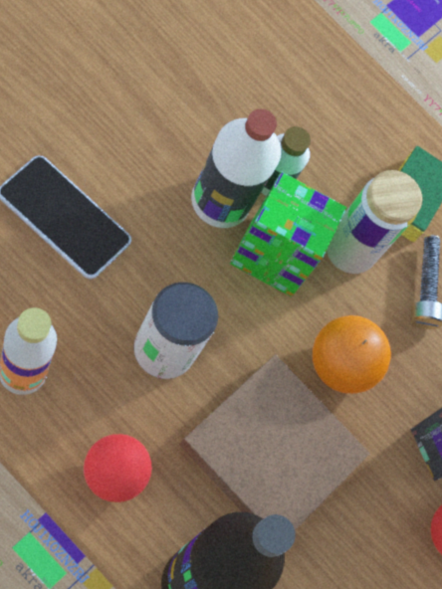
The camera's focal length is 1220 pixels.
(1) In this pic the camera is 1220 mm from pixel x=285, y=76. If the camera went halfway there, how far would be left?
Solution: That comes to 610 mm.
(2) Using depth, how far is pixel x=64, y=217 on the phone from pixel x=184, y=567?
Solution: Straight line: 350 mm.
